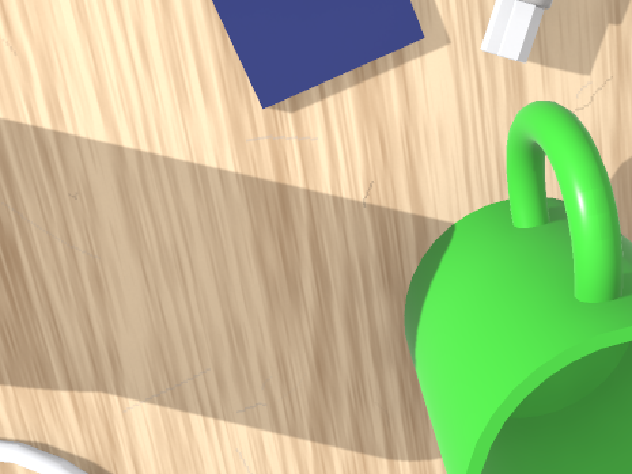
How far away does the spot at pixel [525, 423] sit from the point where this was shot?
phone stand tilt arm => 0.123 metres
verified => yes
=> 0.253 metres
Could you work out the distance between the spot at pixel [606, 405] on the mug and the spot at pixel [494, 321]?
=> 0.087 metres
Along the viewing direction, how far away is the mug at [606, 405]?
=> 0.244 metres
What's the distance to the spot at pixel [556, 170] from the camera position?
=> 0.165 metres
